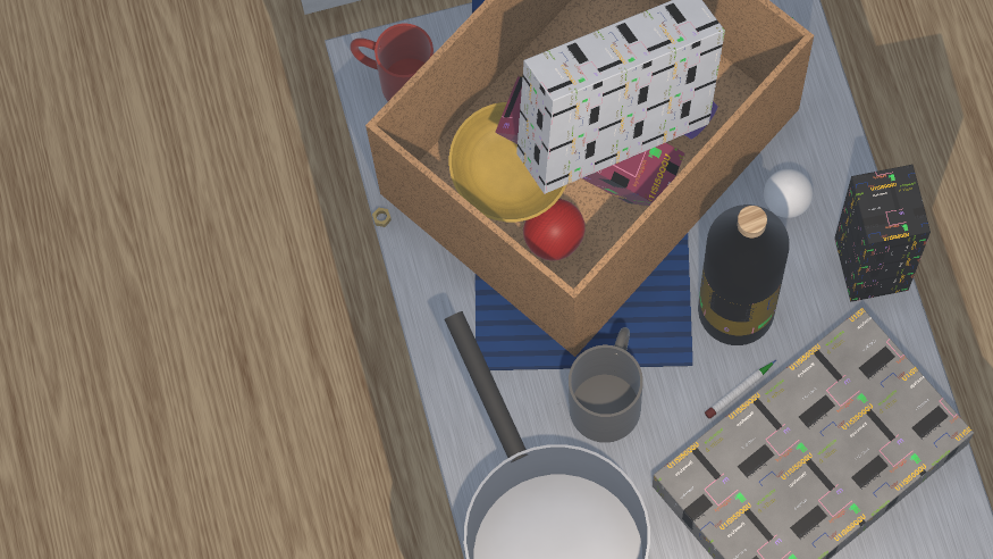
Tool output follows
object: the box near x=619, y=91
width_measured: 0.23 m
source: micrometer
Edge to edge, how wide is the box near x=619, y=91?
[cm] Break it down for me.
Real size ≈ 23.0 cm (as stated)
So the width is 23.0 cm.
